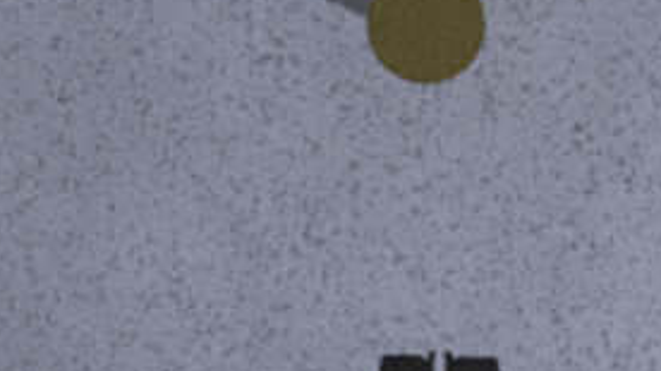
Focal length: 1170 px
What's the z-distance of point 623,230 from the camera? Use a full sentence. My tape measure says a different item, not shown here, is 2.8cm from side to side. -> Relative to the camera, point 623,230 sits at a depth of 34.4cm.
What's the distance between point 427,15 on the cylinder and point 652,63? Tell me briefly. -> Straight-line distance, point 427,15 on the cylinder to point 652,63: 8.6cm.
